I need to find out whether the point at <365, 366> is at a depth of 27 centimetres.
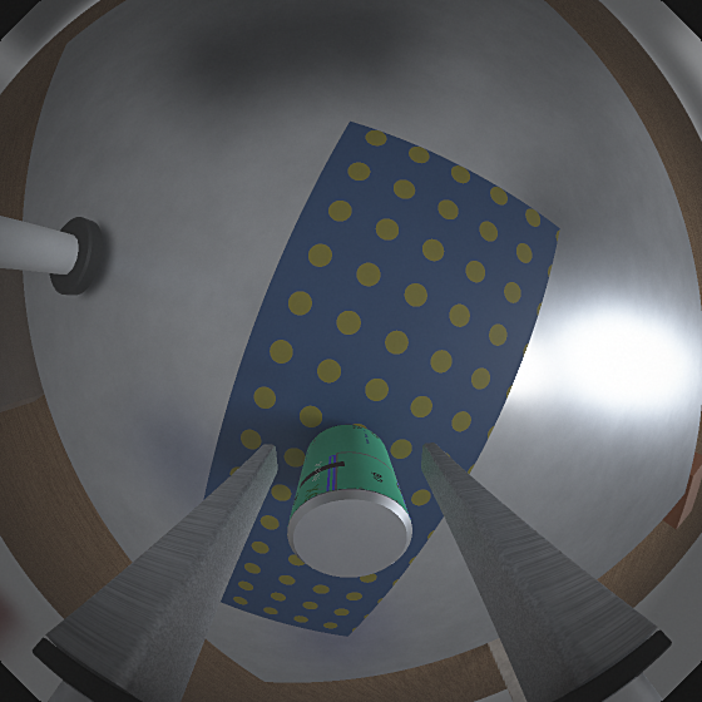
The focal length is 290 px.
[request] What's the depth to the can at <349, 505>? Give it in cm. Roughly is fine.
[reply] ~14 centimetres.
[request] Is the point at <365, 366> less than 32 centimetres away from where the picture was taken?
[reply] Yes.
